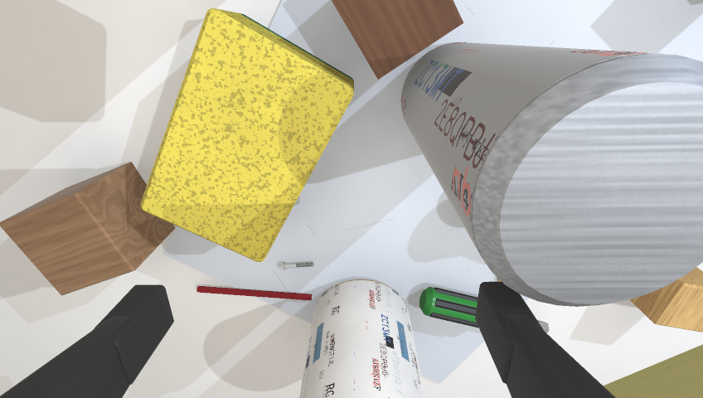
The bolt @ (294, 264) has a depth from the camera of 23 cm.
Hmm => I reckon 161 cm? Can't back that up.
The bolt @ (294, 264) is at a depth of 23 cm.
